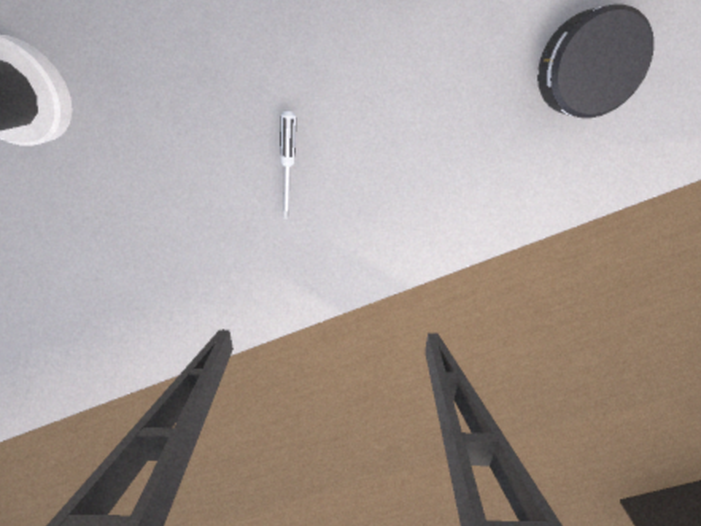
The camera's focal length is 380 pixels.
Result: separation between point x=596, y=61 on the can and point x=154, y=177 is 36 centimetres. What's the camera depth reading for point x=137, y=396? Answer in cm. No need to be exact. 157
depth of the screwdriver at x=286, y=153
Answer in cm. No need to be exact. 32
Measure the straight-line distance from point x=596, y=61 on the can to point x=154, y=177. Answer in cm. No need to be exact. 36
